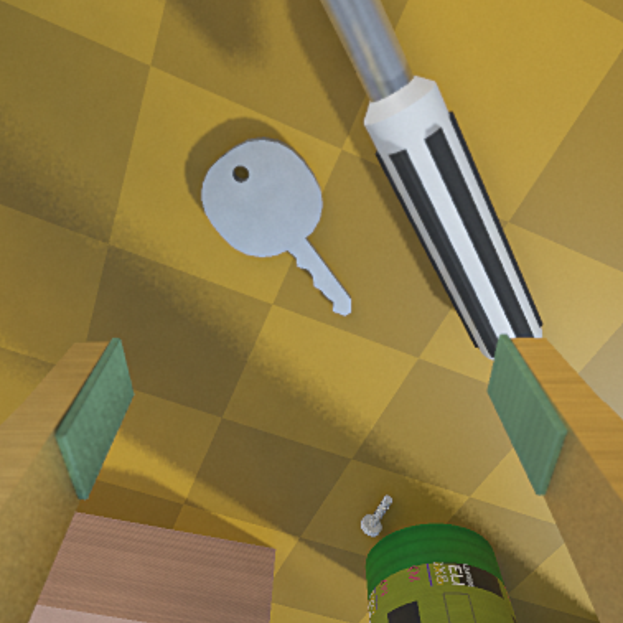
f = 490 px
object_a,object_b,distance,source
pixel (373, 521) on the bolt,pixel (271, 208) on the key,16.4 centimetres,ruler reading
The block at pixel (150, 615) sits 22.4 centimetres from the camera.
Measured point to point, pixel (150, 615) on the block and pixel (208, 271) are 16 centimetres apart.
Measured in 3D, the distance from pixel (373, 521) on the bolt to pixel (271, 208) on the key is 16.4 centimetres.
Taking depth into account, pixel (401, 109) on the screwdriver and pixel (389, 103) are 0.4 centimetres apart.
